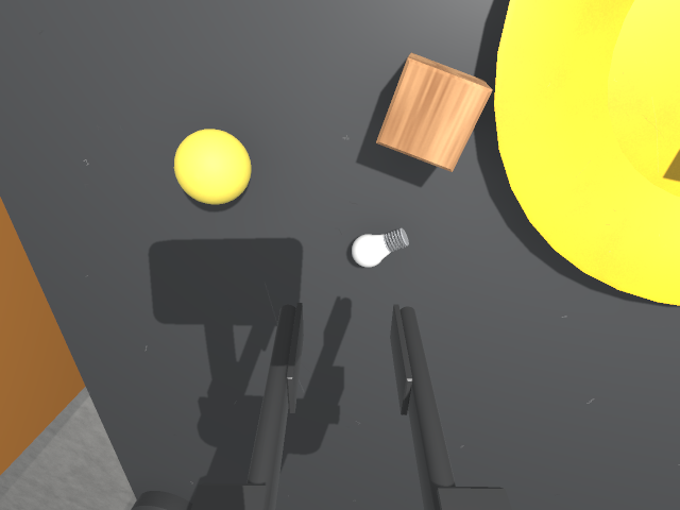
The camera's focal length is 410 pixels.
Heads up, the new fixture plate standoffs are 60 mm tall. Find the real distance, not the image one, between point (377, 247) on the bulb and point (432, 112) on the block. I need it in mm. Approximately 89 mm
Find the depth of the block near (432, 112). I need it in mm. Approximately 187 mm
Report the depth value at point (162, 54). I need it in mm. Approximately 237 mm
